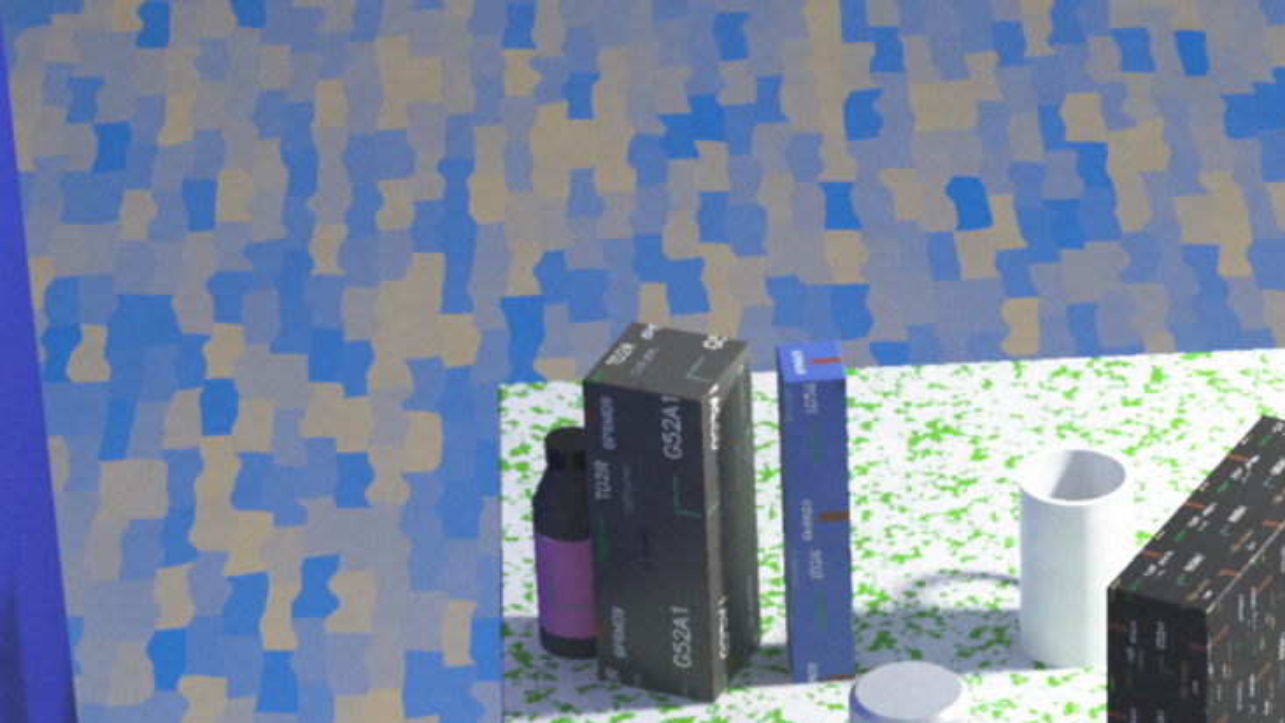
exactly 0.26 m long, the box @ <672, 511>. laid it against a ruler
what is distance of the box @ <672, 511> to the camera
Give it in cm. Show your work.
Actual size ~ 26.0 cm (from the question)
Edges: (664, 329), (679, 696)
Size in the image = sqrt((679 - 664)**2 + (696 - 329)**2) = 367 px
Focal length ~ 6370 px
Depth = focal length * actual size / size in the image = 6370 * 26.0 / 367 = 451.3 cm
